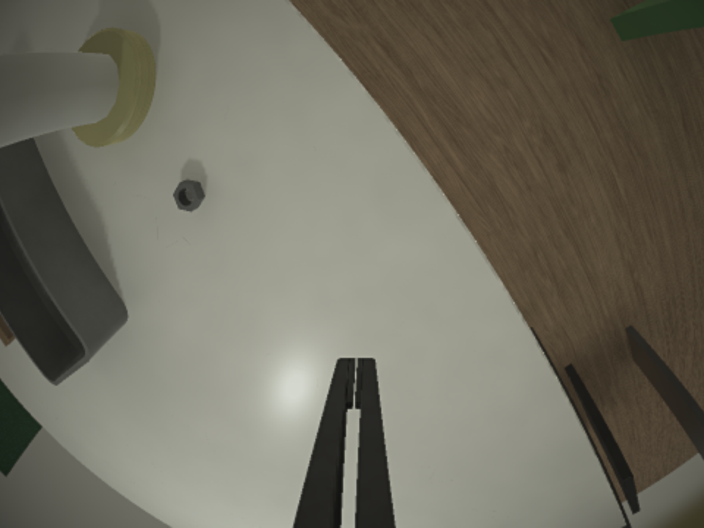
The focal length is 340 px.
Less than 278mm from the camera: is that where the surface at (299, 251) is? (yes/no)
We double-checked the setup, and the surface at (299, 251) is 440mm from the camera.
No.
